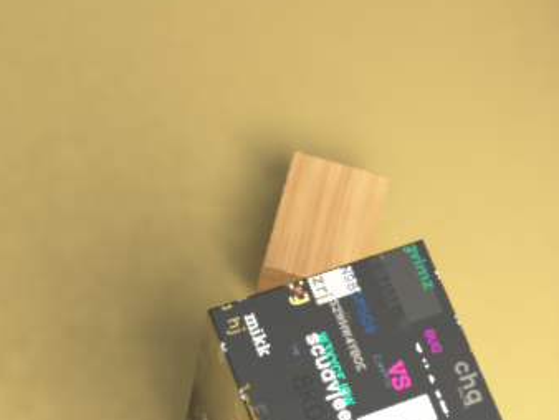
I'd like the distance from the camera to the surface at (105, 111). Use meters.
approximately 0.714 meters
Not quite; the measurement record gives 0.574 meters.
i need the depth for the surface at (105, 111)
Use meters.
0.574 meters
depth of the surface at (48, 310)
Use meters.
approximately 0.543 meters
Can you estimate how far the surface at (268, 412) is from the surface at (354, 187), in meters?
approximately 0.179 meters
